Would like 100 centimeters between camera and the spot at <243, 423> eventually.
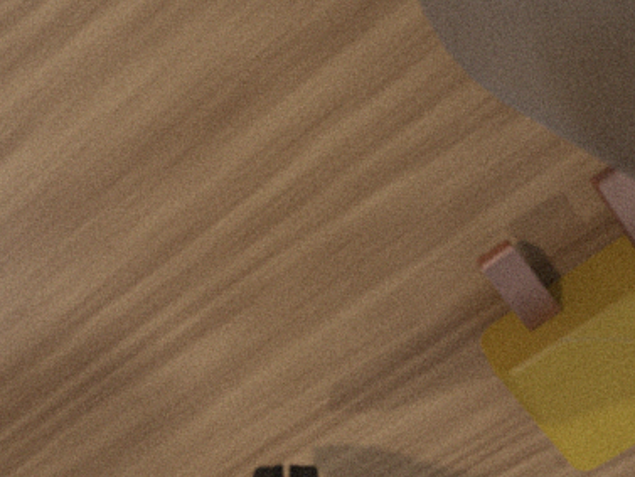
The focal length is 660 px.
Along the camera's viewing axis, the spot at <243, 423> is 13.1 centimeters out.
